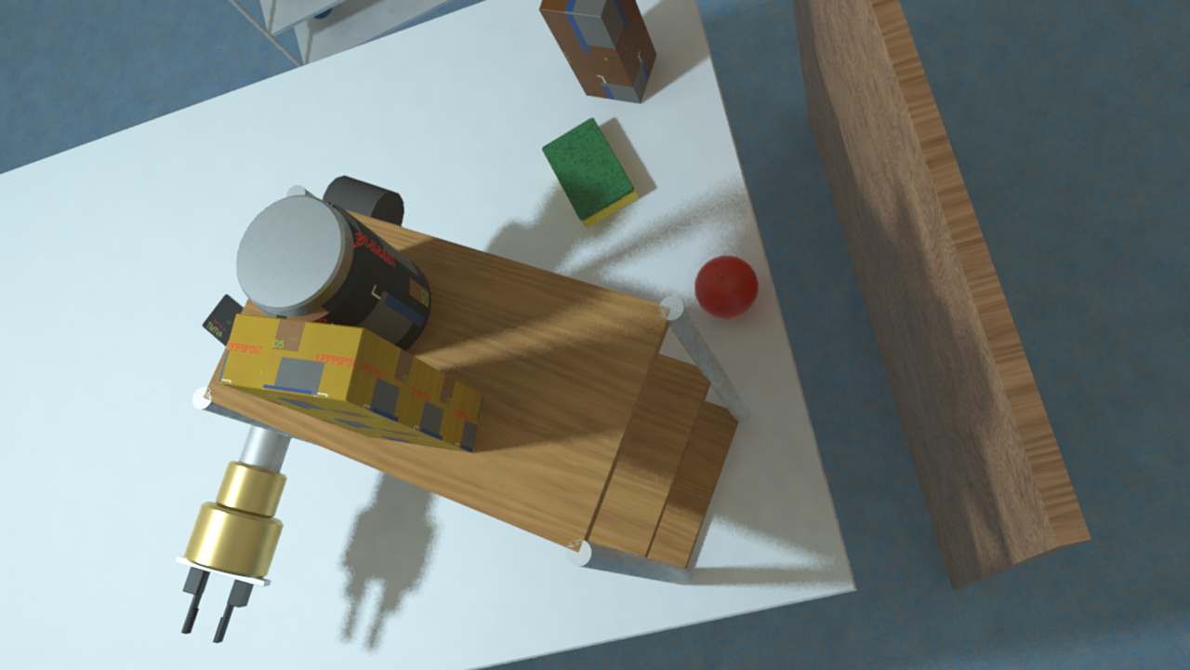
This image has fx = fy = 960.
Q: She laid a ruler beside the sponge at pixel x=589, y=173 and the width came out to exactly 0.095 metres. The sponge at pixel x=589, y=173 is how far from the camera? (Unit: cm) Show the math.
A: True size = 9.5 cm (your figure)
Edges: (562, 188), (615, 157)
Size in pixels = sqrt((615 - 562)**2 + (188 - 157)**2) = 61 px
Depth = focal length * true size / size in pixels = 960 * 9.5 / 61 = 149.5 cm
